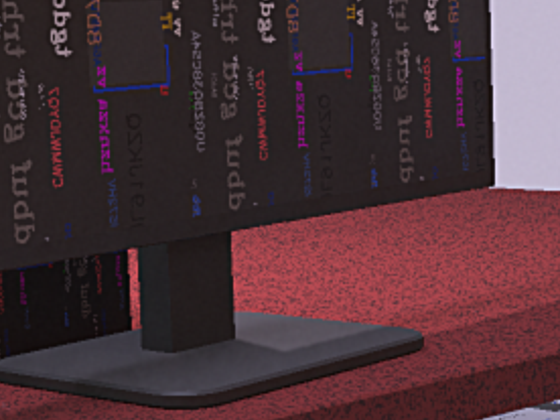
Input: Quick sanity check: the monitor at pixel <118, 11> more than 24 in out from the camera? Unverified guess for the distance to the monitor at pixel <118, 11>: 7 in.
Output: yes
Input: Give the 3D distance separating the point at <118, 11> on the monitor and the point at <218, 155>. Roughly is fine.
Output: 5 in
